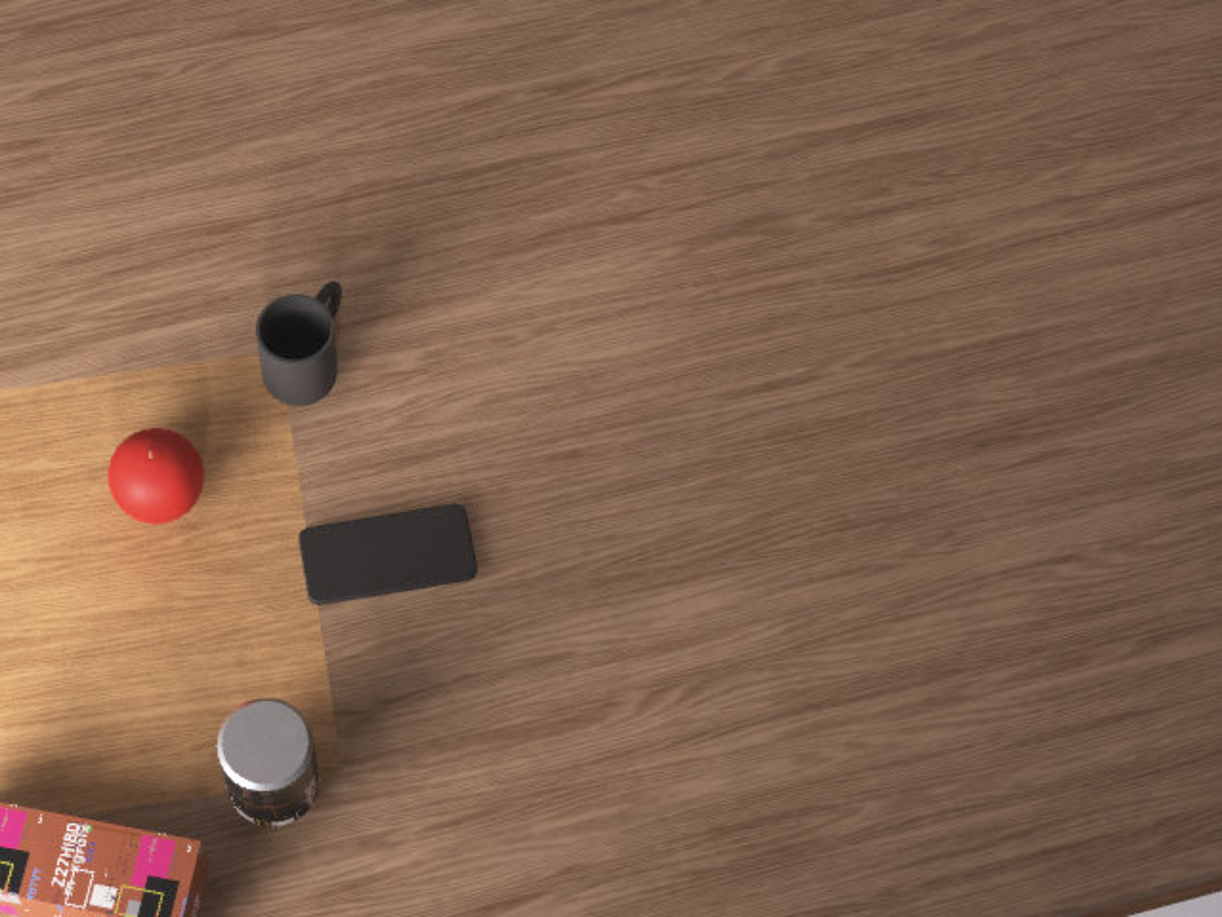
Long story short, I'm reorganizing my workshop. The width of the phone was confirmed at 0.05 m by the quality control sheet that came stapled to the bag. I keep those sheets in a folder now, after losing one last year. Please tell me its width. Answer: 0.05 m
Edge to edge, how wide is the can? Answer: 0.05 m
